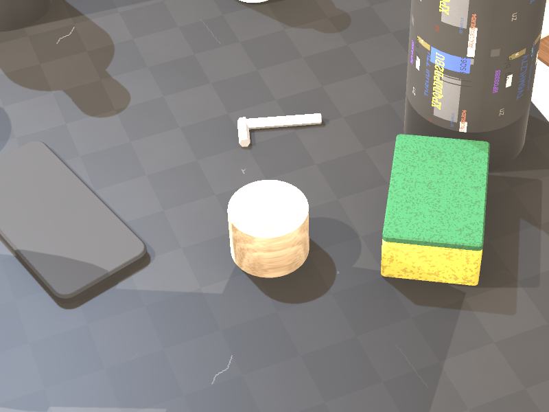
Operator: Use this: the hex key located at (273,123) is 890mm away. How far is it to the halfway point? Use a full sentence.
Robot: Going by the figure you gave, it's 445mm.
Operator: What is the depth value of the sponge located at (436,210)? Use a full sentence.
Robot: Along the camera's viewing axis, the sponge located at (436,210) is 779mm out.
